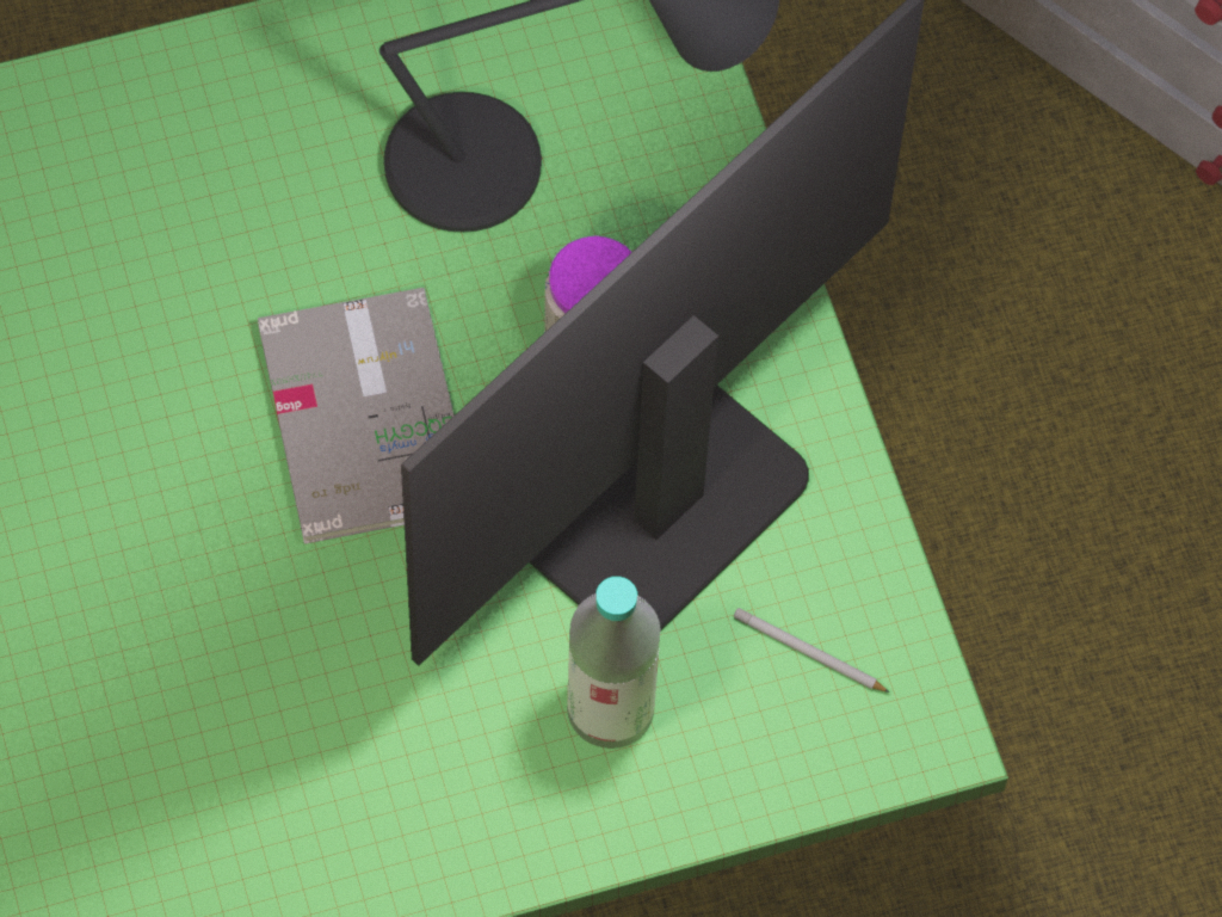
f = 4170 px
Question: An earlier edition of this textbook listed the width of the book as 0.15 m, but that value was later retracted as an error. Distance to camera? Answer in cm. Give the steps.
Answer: Real size ≈ 13.9 cm
Endpoints: (280, 432), (448, 396)
Apparent size = √((448 - 280)² + (432 - 396)²) = 172 px
Distance from the camera = focal length · real size / apparent size = 4170 · 13.9 / 172 = 337.0 cm
